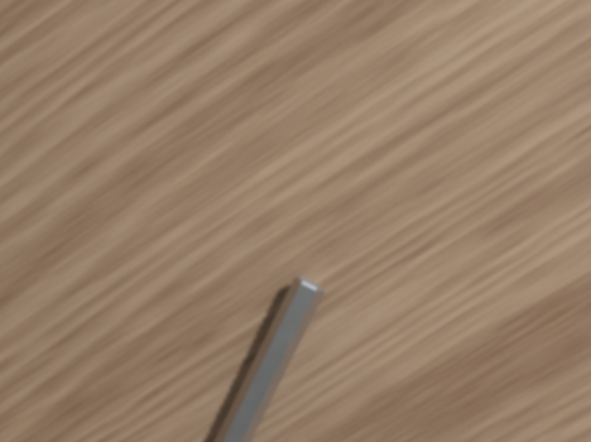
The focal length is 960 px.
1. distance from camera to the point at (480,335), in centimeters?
23.9 centimeters.
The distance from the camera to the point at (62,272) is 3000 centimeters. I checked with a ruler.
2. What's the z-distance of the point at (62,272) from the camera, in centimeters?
3000 centimeters can't be right. It looks like about 24.9 centimeters.
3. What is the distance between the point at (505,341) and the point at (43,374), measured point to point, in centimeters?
12 centimeters.
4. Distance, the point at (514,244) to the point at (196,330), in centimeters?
8.3 centimeters.
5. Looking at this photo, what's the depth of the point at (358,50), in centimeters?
23.7 centimeters.
